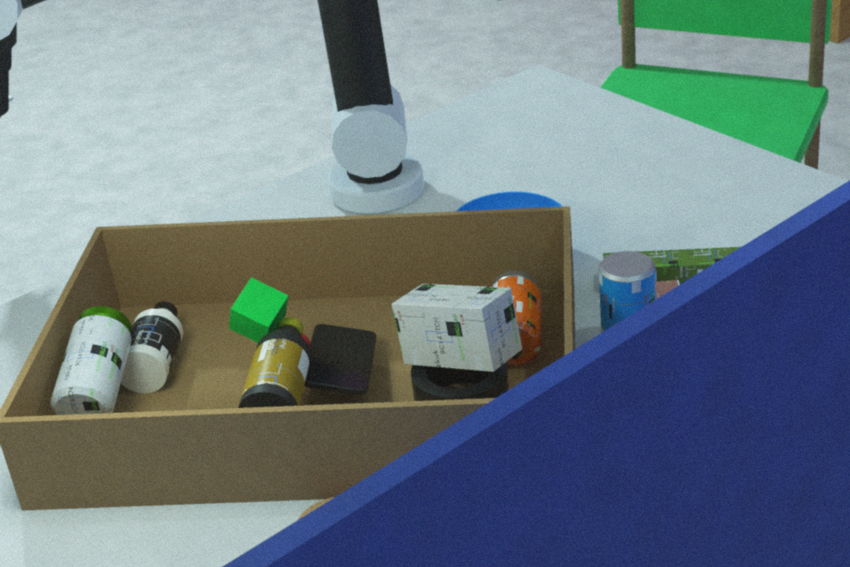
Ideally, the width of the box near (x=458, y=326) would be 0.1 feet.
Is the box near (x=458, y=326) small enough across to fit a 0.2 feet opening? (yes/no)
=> no
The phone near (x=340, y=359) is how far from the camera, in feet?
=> approx. 5.5 feet
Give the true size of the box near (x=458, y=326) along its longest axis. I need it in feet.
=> approx. 0.5 feet
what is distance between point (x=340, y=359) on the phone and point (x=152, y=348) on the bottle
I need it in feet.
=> approx. 0.7 feet
